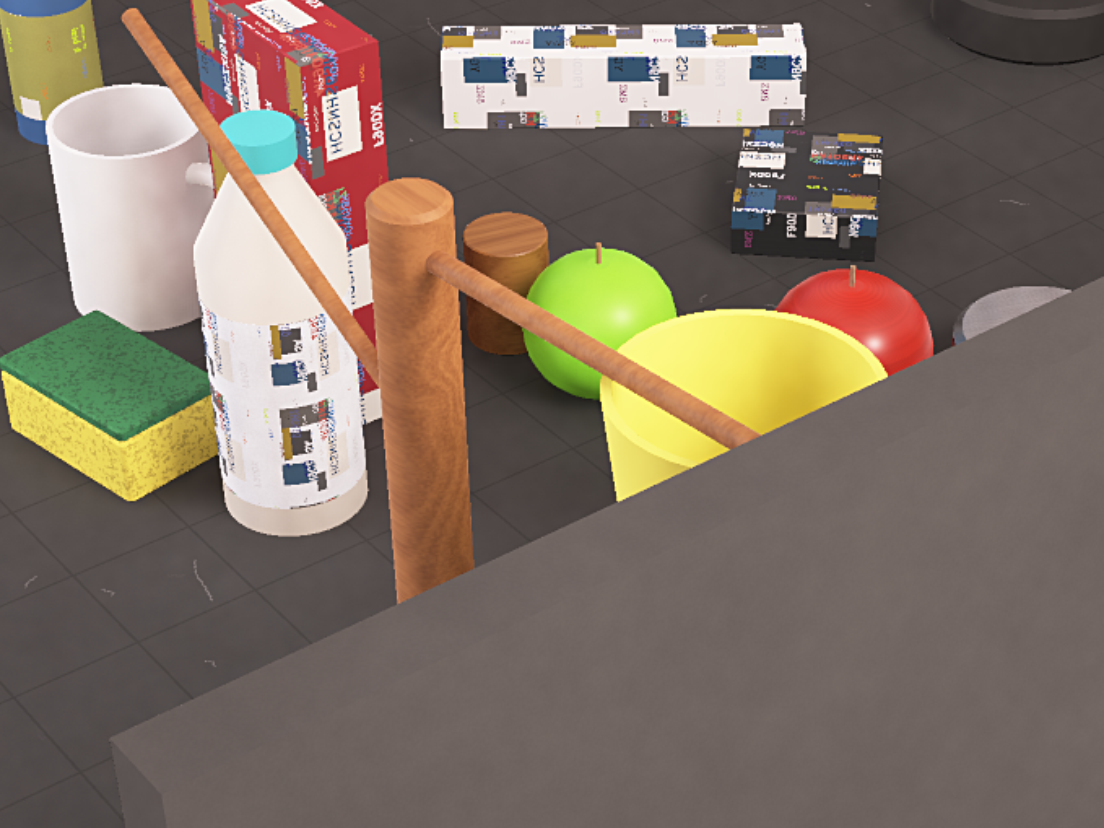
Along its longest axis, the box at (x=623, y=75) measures 19.7 centimeters.
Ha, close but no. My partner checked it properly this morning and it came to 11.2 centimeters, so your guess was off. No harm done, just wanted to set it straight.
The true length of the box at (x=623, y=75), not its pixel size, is 11.2 centimeters.
